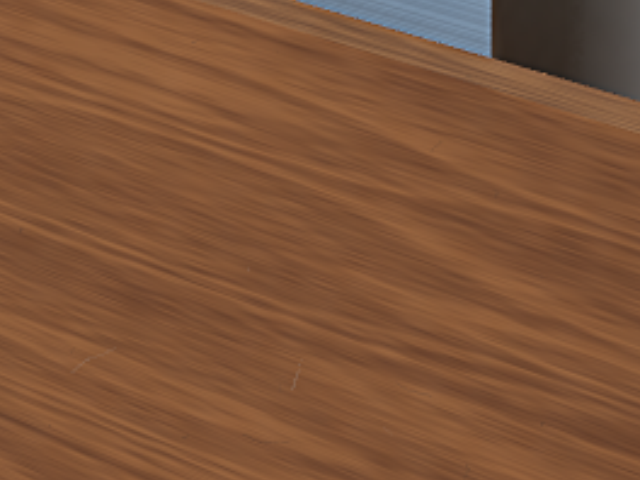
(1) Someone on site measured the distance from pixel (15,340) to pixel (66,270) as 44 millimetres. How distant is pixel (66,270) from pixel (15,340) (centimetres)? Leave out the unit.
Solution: 4.4
